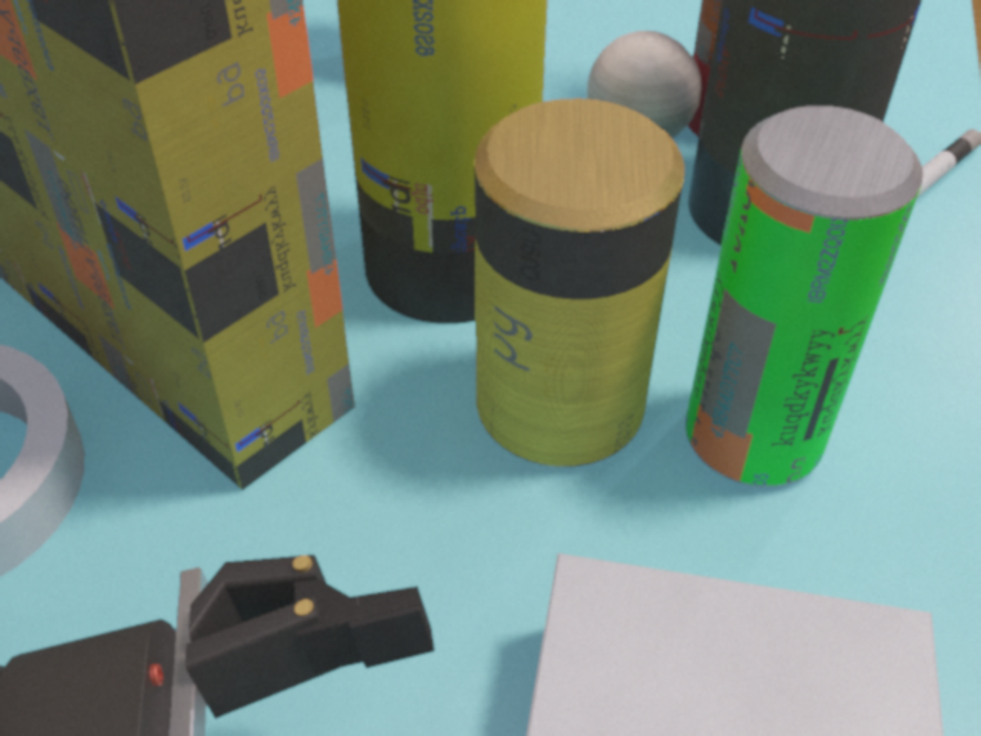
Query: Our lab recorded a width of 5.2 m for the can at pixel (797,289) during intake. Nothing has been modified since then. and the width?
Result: About 5.2 centimeters, going by the photo. Is 5.2 m a typo?
